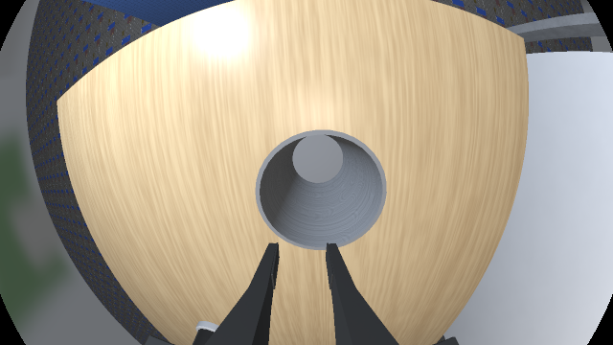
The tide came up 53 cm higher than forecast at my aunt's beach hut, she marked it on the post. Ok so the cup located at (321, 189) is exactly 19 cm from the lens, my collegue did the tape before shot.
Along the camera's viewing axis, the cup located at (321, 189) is 19 cm out.
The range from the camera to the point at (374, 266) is 24.1 cm.
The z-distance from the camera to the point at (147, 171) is 20.7 cm.
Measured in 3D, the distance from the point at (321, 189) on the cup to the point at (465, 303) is 44.2 cm.
